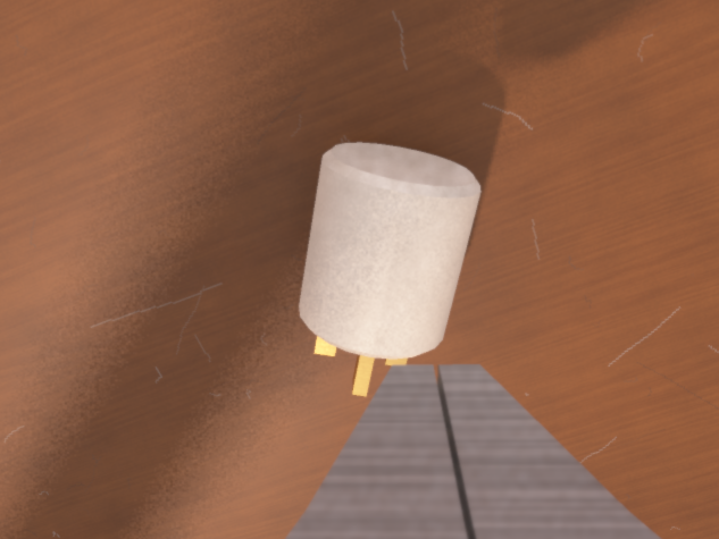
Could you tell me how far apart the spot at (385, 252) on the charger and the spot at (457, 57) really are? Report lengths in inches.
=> 2.5 in
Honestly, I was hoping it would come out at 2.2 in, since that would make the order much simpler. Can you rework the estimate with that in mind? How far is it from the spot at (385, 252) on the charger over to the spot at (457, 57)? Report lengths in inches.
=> 2.5 in
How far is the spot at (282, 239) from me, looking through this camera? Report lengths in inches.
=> 7.7 in
